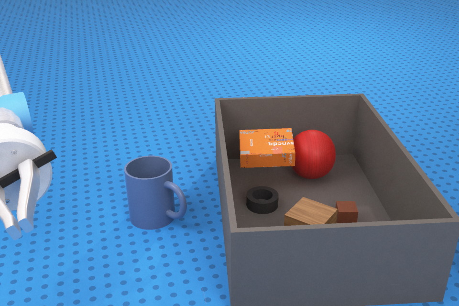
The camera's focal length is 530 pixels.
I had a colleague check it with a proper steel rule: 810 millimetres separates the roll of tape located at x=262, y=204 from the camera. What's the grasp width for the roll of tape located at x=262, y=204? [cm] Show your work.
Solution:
Distance = 81.0 cm, as given
Opposite edges: (246, 200), (278, 200)
Apparent size = 278 - 246 = 32 px
Actual size = distance * apparent size / focal length = 81.0 * 32 / 530 = 4.9 cm
